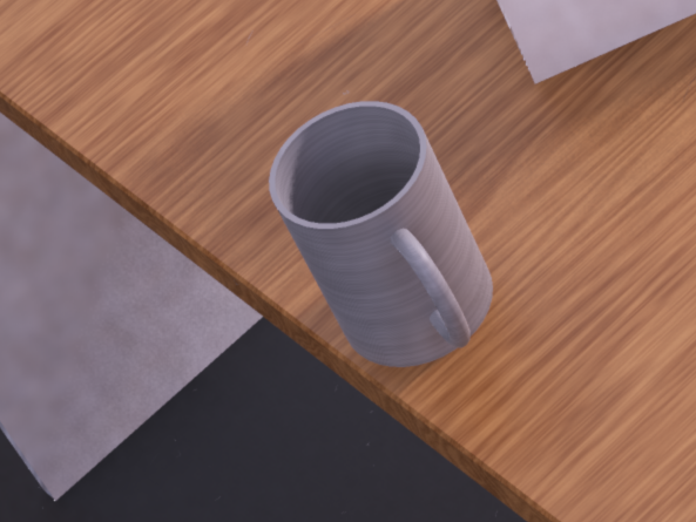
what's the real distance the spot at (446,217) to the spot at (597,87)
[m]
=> about 0.16 m
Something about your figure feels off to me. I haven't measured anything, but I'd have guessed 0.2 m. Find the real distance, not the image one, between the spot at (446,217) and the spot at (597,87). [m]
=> about 0.16 m
